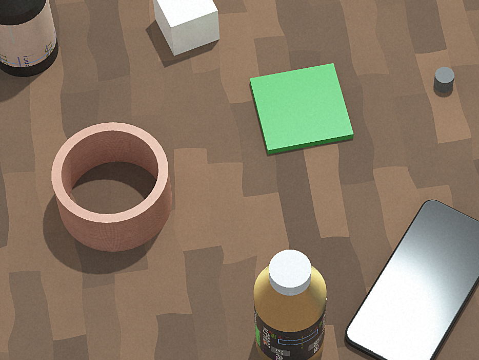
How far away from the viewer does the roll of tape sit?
around 1.27 m
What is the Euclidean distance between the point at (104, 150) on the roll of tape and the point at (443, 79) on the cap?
around 0.29 m
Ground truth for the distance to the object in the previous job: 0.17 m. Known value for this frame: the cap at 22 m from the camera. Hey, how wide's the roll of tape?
around 0.09 m
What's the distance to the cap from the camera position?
I think there's been a mix-up: it looks like 1.31 m, not 22 m.
